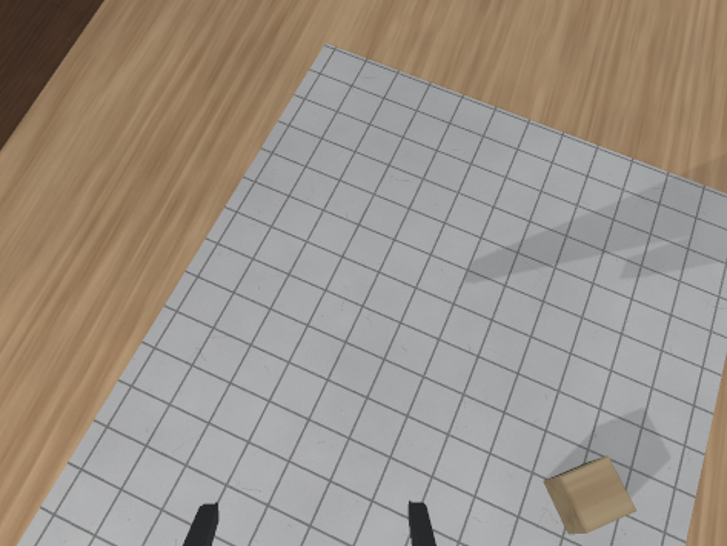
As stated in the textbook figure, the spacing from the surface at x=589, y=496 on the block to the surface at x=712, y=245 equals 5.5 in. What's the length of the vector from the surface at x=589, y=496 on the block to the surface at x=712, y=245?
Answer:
5.5 in
